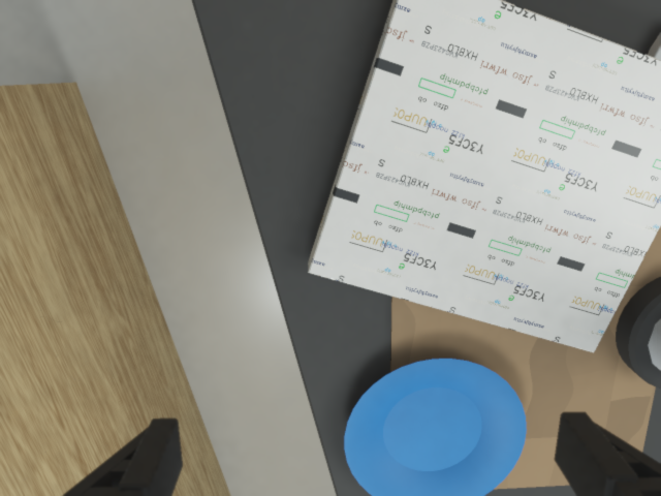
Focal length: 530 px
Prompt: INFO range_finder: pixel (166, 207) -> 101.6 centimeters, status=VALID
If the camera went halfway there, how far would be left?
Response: That comes to 50.8 centimeters.

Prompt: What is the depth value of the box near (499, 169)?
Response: It's 33.4 centimeters away.

